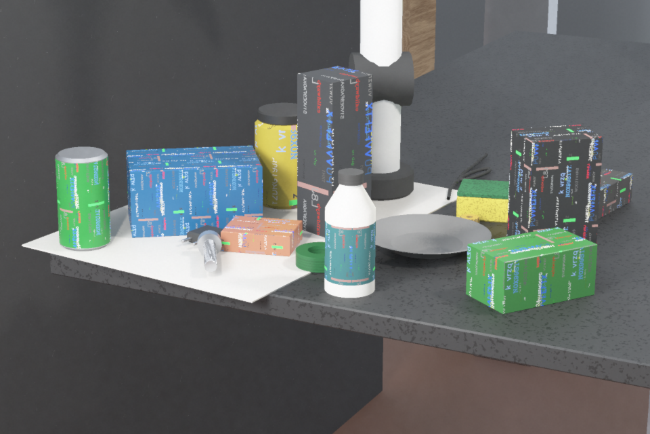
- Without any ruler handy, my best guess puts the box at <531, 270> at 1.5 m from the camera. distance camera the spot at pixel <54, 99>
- 2.48 m
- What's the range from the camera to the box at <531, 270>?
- 1.8 m
